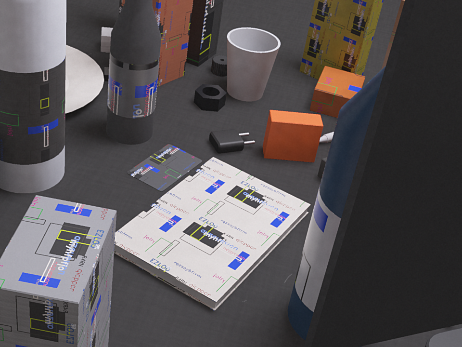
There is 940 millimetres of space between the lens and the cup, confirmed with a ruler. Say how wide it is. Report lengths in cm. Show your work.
Depth: about 94.0 cm (from the question)
Edge pixels: (227, 64), (273, 64)
Span in pixels = 273 - 227 = 46 px
Focal length: about 750 px
Physical span = depth * span in pixels / focal length = 94.0 * 46 / 750 = 5.8 cm
